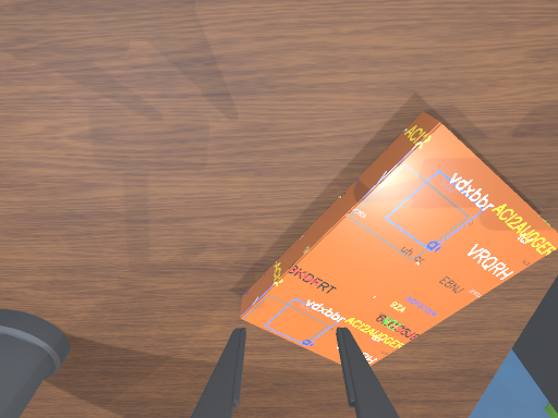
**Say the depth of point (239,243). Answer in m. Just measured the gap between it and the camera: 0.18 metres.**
It's 0.18 metres, as stated.

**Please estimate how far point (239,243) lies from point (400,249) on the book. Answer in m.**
I get 0.09 metres.

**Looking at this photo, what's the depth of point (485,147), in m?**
It's 0.148 metres away.

